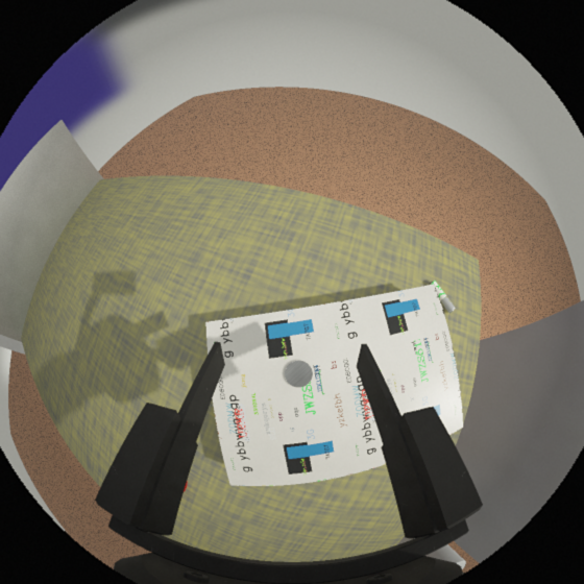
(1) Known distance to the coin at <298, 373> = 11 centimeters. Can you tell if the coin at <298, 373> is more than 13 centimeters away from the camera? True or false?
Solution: false
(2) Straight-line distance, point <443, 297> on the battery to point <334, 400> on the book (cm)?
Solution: 13 centimeters
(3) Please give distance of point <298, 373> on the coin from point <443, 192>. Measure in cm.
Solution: 153 centimeters
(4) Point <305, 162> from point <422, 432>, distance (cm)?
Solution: 135 centimeters
